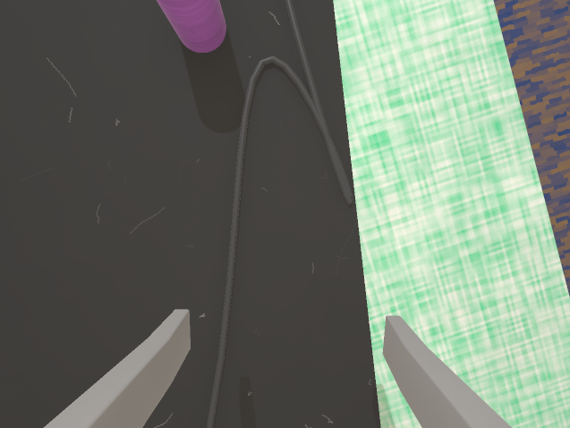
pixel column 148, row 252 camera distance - 21.1 cm.
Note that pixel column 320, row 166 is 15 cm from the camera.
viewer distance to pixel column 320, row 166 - 15 cm.
